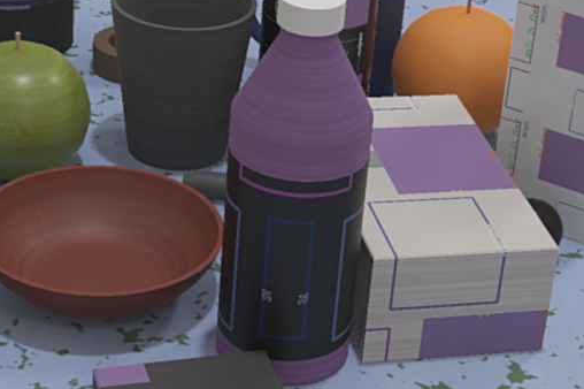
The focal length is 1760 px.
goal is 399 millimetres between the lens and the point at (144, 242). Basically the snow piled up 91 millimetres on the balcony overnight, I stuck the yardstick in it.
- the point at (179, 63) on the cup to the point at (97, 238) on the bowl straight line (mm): 111
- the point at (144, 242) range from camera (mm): 937
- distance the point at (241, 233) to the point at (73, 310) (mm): 98
